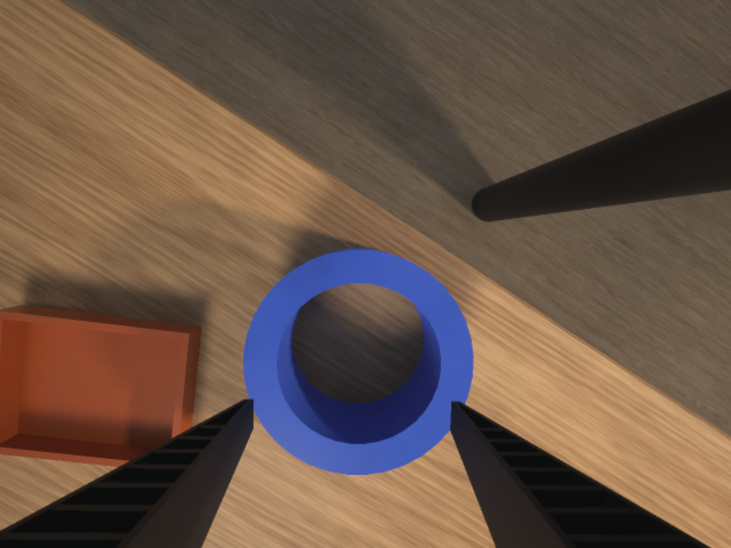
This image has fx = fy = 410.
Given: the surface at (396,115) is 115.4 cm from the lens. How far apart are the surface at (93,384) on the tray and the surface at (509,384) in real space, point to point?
Approx. 26.7 cm.
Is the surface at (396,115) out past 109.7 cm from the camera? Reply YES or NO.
YES.
